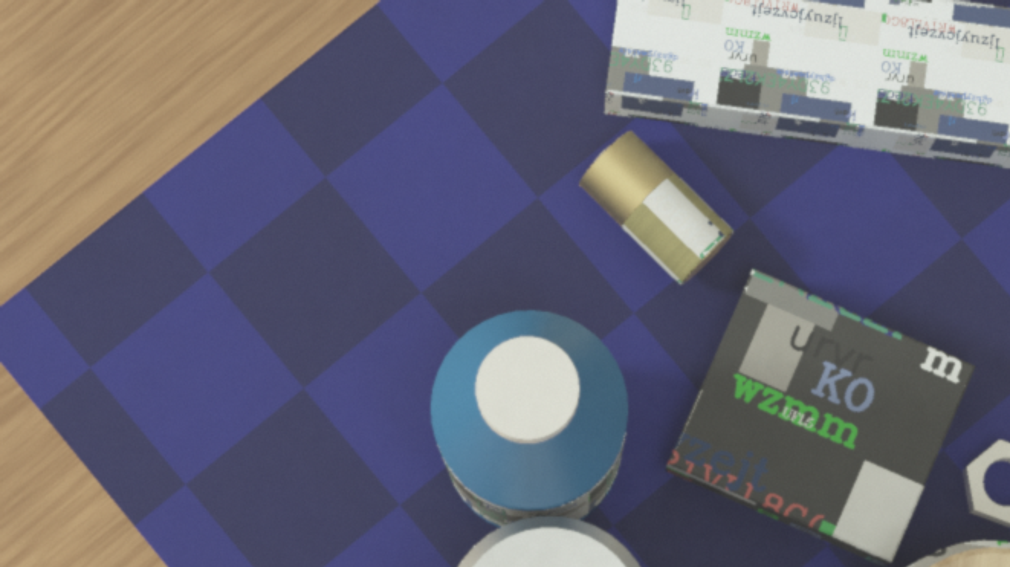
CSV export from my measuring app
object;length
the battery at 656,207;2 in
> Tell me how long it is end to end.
2 in
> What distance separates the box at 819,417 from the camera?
43.8 in
